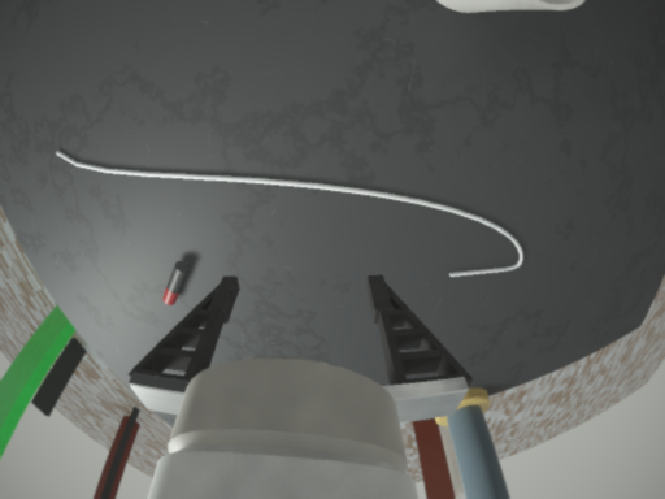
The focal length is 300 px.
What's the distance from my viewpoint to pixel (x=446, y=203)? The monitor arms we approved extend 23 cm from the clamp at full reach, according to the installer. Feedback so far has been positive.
around 22.8 cm
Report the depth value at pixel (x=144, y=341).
around 31.3 cm
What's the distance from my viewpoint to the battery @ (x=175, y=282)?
around 24.8 cm
